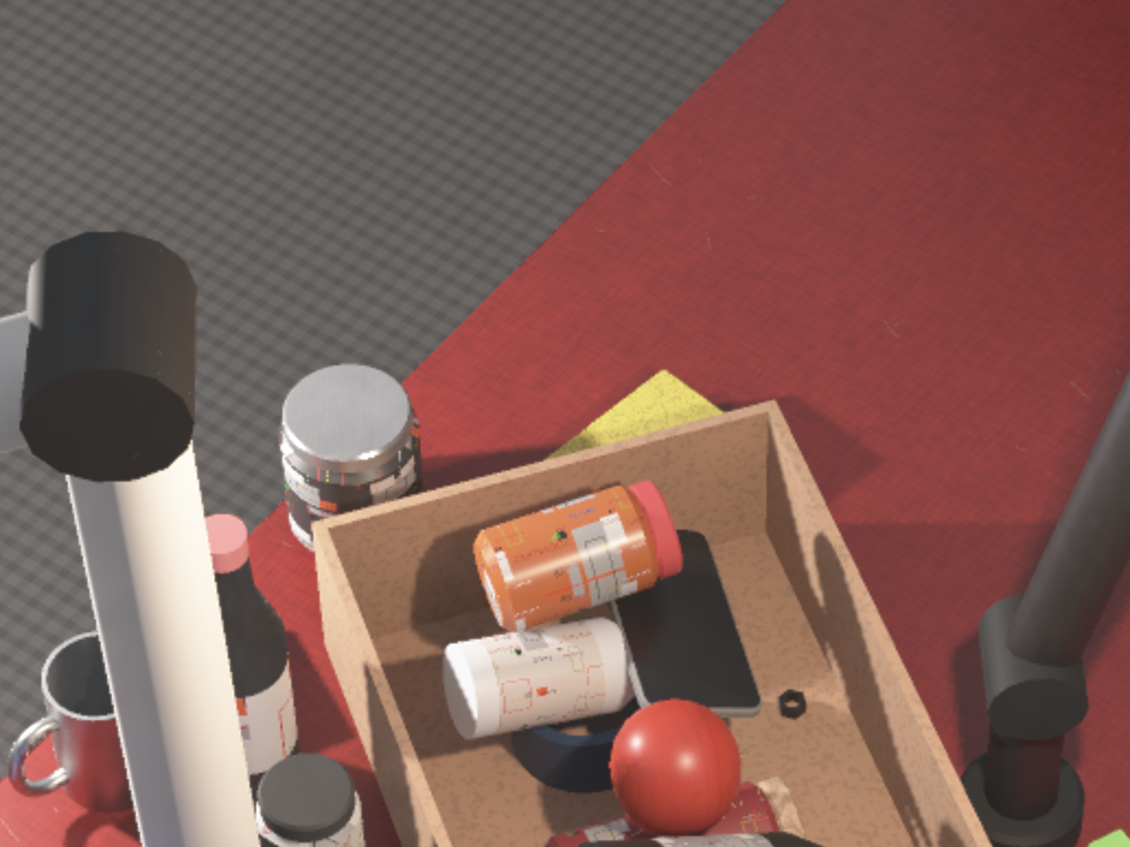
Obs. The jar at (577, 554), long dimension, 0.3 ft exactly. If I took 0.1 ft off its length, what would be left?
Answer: Going by the figure you gave, it's 0.2 ft.
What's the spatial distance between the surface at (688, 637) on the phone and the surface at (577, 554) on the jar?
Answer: The segment joining the surface at (688, 637) on the phone and the surface at (577, 554) on the jar has a length of 0.2 ft.
